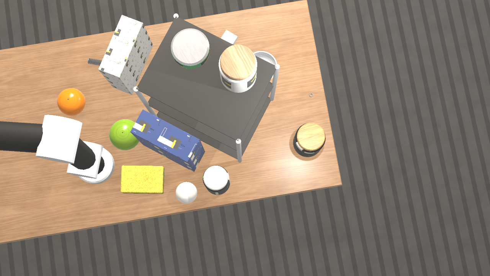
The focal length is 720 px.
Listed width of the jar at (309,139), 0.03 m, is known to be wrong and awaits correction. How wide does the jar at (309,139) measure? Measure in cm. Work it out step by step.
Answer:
Distance from the camera ≈ 182.4 cm
Endpoints: (296, 133), (322, 146)
Apparent span = √((322 - 296)² + (146 - 133)²) = 29 px
True span = distance from the camera × apparent span / focal length = 182.4 × 29 / 720 = 7.3 cm
